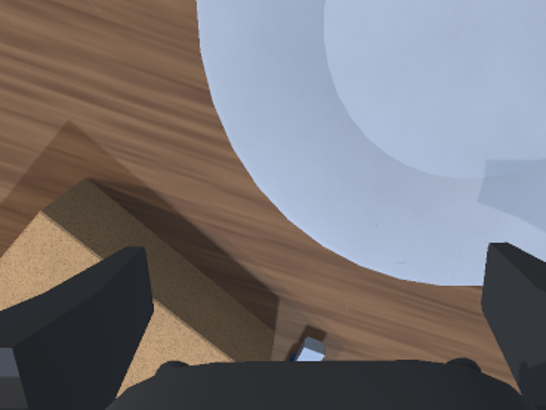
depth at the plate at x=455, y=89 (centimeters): 22.4
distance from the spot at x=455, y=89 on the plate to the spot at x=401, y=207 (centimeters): 5.9
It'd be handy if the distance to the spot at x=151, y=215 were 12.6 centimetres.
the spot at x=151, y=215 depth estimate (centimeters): 26.4
